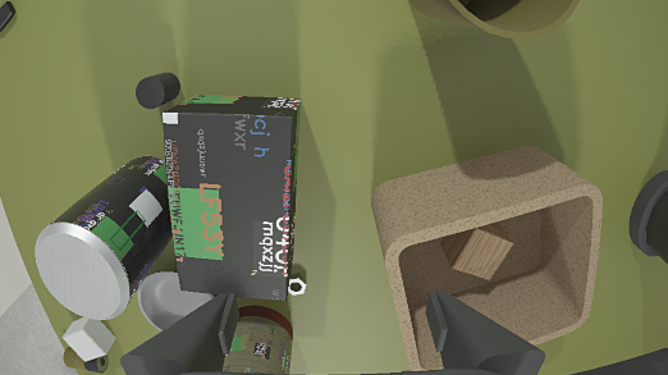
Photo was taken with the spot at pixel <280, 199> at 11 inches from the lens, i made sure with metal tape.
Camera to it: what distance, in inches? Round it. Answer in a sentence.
It's 11 inches, as stated.

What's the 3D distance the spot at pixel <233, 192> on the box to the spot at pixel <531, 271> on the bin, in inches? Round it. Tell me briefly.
Straight line: 13 inches.

